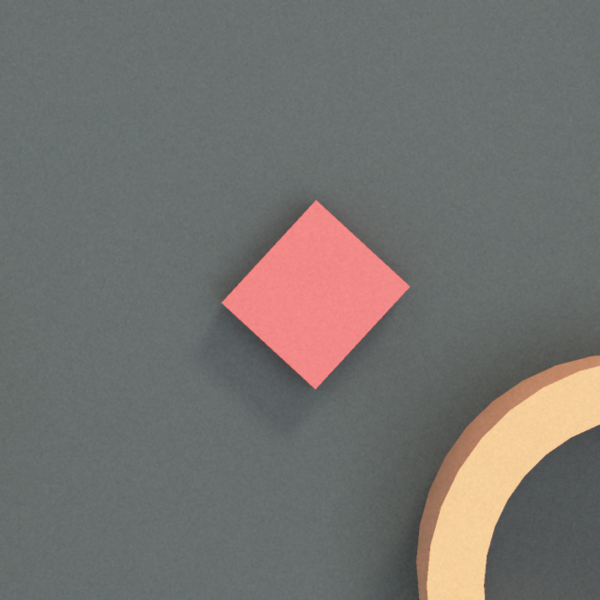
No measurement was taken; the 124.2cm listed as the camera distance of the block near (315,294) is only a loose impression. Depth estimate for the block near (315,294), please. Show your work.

Real size ≈ 3.0 cm
Edges: (269, 252), (362, 337)
Size in pixels = √((362 - 269)² + (337 - 252)²) = 126 px
Focal length ≈ 2440 px
Distance from the camera = focal length · real size / size in pixels = 2440 · 3.0 / 126 = 58.1 cm
